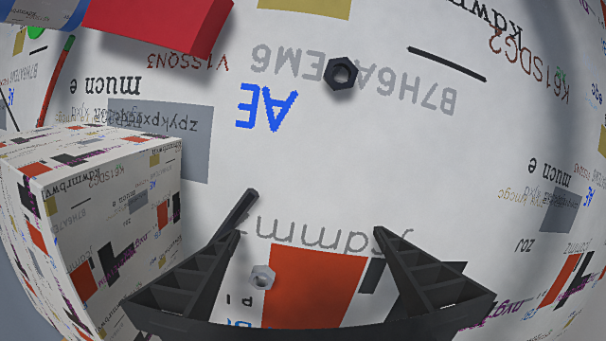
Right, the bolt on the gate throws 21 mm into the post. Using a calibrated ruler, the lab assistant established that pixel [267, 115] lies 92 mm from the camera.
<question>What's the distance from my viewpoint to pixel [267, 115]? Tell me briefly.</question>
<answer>The answer is 92 mm.</answer>
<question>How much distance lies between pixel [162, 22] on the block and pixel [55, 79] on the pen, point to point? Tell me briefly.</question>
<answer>It comes to 113 mm.</answer>
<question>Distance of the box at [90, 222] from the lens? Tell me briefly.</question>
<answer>Depth: 45 mm.</answer>
